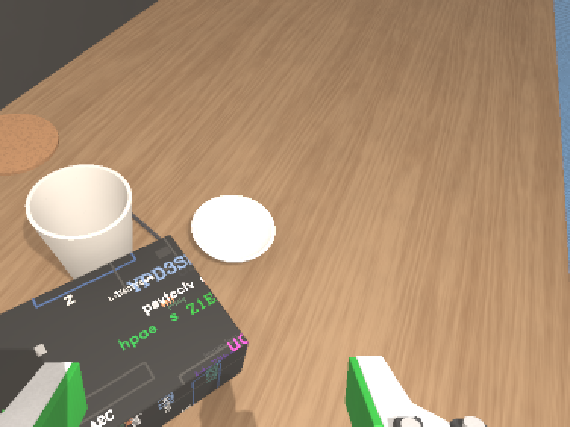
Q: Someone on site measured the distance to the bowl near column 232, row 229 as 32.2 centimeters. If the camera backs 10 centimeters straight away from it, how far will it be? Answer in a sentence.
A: That would be 42.2 centimeters.
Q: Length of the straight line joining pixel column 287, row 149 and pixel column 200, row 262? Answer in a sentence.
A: Between pixel column 287, row 149 and pixel column 200, row 262, the distance is 15 centimeters.
